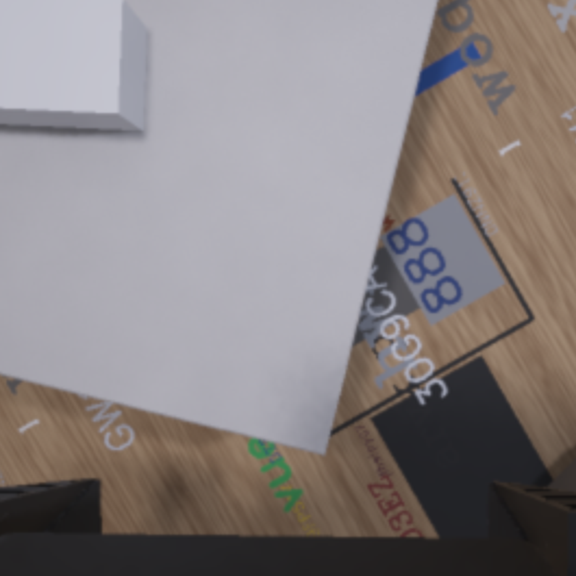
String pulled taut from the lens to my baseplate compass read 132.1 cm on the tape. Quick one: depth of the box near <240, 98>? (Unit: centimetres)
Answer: ~18.8 cm
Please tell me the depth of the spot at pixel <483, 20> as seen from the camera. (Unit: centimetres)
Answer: ~25.1 cm
